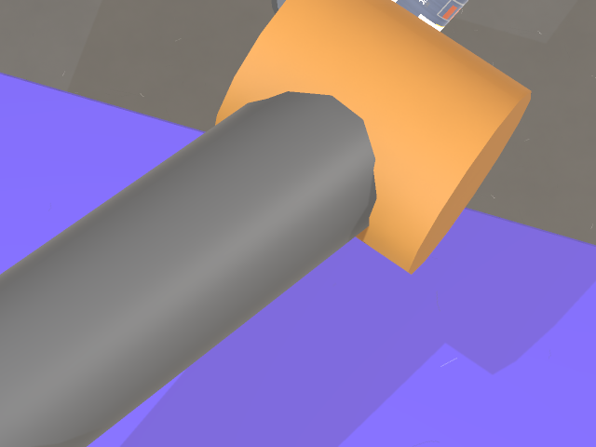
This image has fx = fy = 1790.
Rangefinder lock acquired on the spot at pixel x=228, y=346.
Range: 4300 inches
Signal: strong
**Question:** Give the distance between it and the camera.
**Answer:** I think there's been a mix-up: it looks like 52 inches, not 4300 inches.

